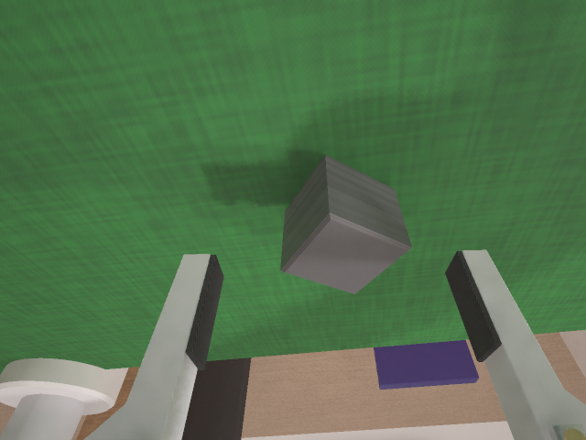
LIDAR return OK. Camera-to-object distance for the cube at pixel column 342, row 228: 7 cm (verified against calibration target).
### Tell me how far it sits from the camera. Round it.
7 cm

